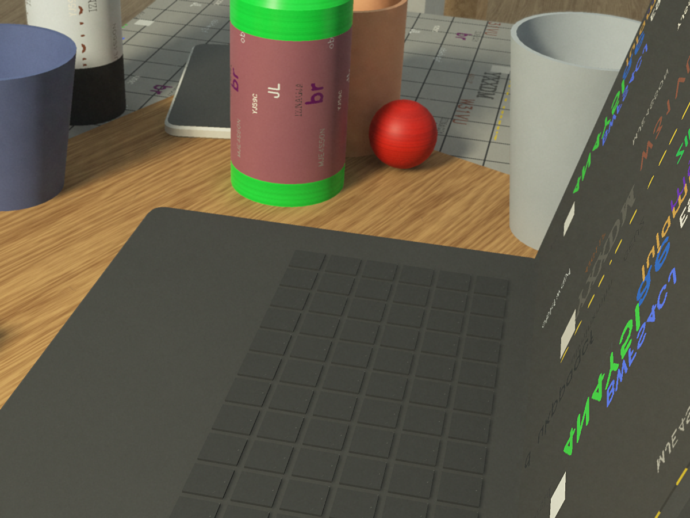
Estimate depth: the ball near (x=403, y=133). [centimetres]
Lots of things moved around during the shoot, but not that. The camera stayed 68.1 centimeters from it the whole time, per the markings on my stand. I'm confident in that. 68.1 centimeters.
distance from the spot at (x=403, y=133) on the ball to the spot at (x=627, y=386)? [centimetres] ~37.8 centimeters.
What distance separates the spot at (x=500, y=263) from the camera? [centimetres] ~58.8 centimeters.
